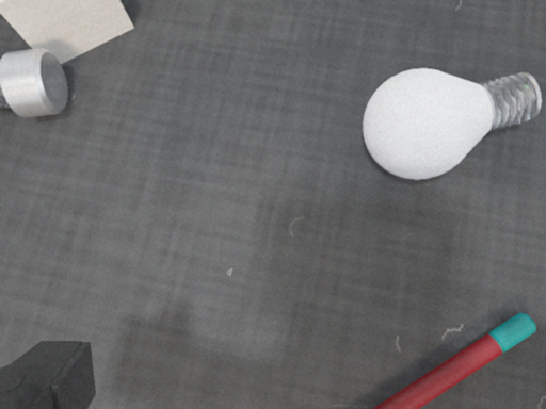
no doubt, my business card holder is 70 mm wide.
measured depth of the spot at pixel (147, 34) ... 205 mm
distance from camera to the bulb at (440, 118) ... 146 mm
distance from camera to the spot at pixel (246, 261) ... 173 mm
